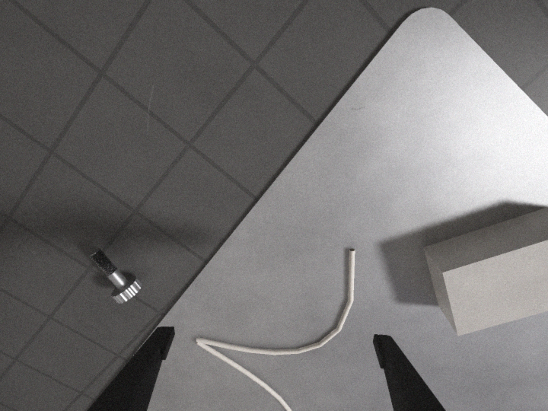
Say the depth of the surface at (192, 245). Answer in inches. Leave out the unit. 8.8
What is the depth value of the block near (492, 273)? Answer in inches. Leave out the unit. 7.7
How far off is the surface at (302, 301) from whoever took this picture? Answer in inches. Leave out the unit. 9.4
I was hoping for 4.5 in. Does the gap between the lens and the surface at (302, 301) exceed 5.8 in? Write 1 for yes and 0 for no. 1
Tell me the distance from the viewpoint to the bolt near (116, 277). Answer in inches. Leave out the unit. 8.6
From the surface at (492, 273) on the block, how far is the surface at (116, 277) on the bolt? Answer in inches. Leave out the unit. 9
